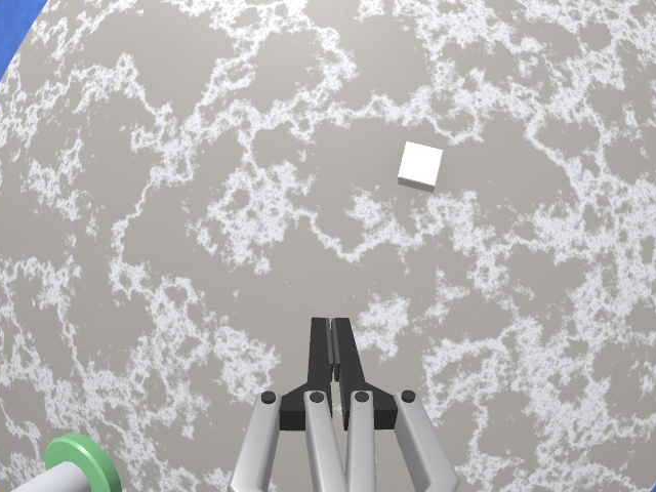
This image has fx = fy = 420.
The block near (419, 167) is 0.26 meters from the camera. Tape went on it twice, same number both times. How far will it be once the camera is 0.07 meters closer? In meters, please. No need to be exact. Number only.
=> 0.19
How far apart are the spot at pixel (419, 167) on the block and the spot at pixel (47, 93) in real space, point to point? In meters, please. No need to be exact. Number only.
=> 0.39
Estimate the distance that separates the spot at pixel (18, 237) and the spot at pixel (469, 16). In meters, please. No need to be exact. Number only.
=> 0.47
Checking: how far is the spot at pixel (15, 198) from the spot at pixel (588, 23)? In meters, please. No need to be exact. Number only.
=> 0.57
